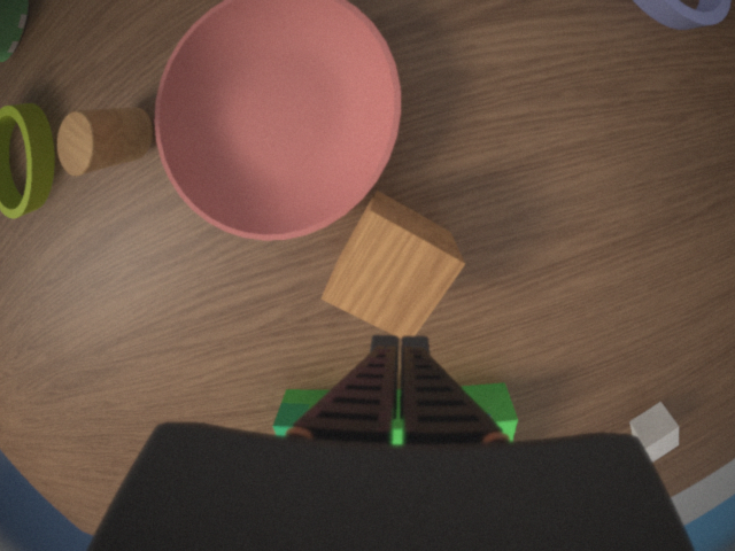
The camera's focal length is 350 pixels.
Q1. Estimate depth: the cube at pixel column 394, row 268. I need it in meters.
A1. 0.151

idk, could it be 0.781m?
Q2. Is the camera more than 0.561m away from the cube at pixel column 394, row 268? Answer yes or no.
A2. no

